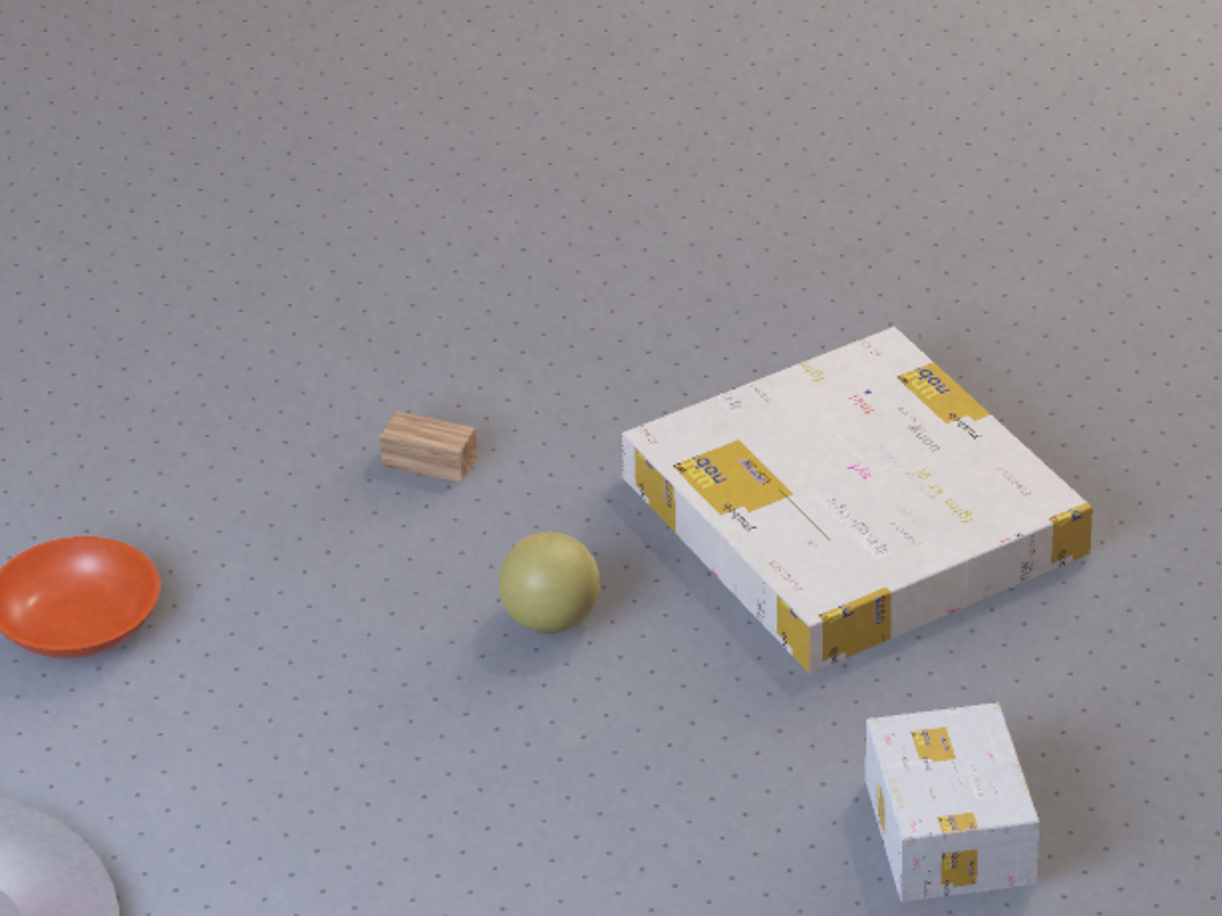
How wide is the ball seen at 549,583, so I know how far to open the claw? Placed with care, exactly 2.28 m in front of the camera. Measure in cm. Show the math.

Depth = 228.0 cm (given)
Edge pixels: (499, 583), (599, 583)
Apparent span = 599 - 499 = 100 px
Focal length: about 4020 px
Real span = depth * apparent span / focal length = 228.0 * 100 / 4020 = 5.7 cm
